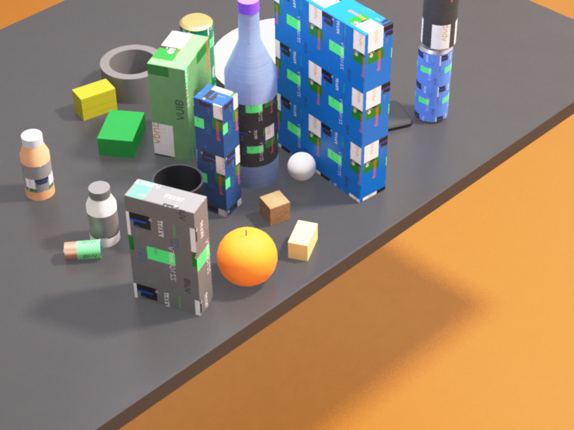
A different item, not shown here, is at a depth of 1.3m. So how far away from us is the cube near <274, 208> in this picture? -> 1.9m
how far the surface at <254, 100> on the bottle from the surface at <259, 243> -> 0.23m
